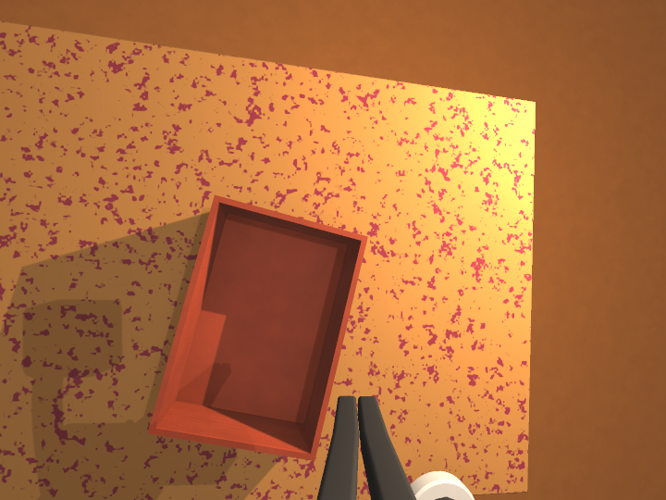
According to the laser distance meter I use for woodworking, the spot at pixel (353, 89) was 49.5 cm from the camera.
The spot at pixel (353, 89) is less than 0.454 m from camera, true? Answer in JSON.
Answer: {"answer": false}
